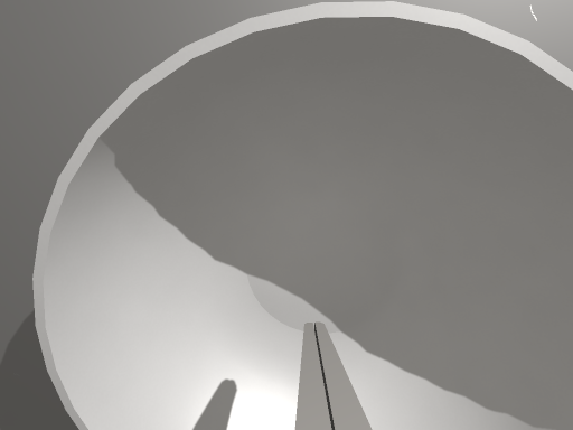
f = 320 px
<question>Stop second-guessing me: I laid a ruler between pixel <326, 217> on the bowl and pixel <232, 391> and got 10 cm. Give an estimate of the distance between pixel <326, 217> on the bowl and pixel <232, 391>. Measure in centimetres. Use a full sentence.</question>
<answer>From pixel <326, 217> on the bowl to pixel <232, 391> it is 10 cm.</answer>
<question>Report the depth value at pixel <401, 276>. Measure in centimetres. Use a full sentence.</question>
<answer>In camera coordinates, pixel <401, 276> has a depth of 16.5 cm.</answer>
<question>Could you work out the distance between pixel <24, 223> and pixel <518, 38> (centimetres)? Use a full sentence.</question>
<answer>The direct distance between pixel <24, 223> and pixel <518, 38> works out to 21.7 cm.</answer>
